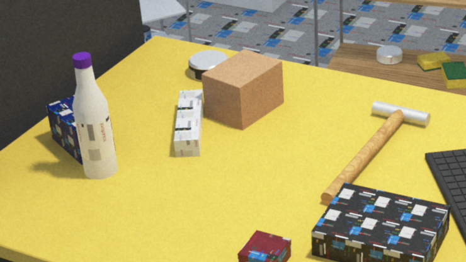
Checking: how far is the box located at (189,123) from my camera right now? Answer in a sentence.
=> Its depth is about 1.74m.
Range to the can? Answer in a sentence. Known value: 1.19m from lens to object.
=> The camera is 1.19m from the can.
